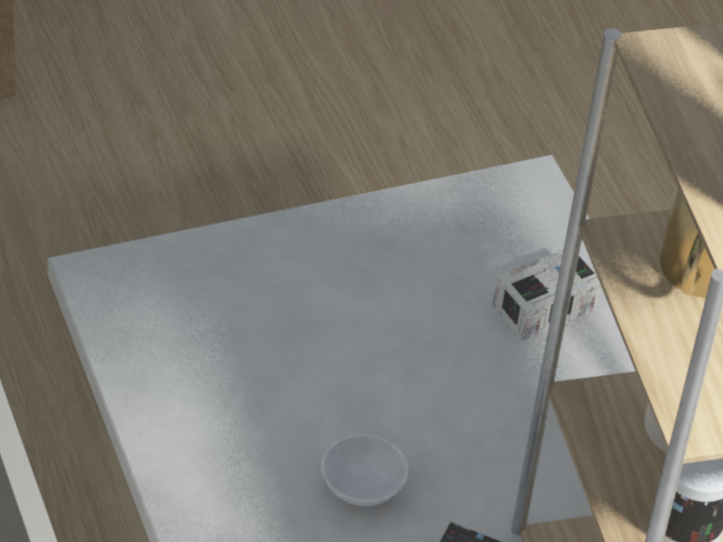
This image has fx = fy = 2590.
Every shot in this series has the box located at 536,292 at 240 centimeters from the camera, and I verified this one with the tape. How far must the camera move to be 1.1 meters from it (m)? 1.3 meters.
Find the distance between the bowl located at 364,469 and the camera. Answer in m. Around 2.28 meters.
